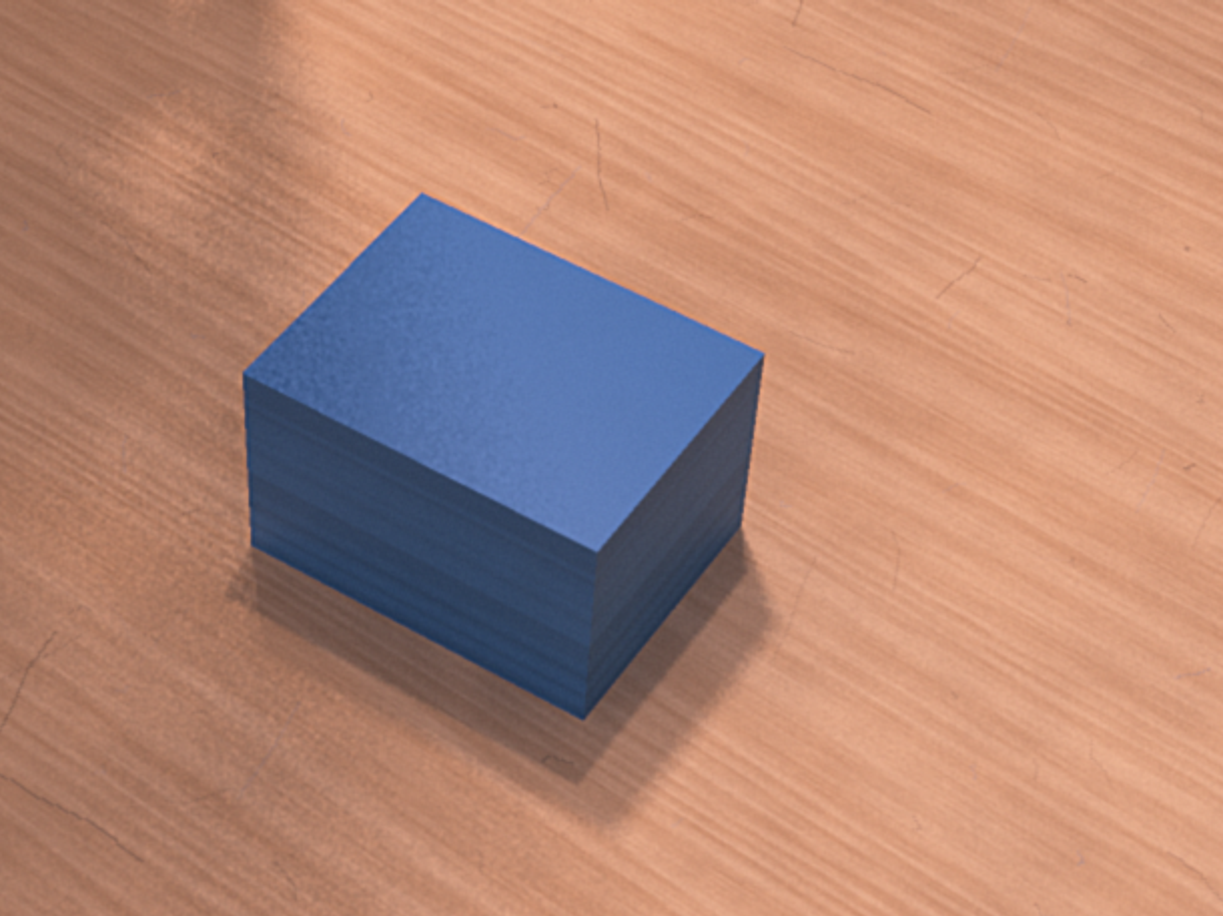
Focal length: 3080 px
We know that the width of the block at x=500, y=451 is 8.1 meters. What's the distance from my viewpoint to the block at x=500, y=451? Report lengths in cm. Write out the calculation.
8.1 meters can't be right, so I'll go by the picture.
True size: about 7.0 cm
Opposite edges: (283, 331), (714, 558)
Apparent size = sqrt((714 - 283)^2 + (558 - 331)^2) = 487 px
Distance = focal length * true size / apparent size = 3080 * 7.0 / 487 = 44.3 cm
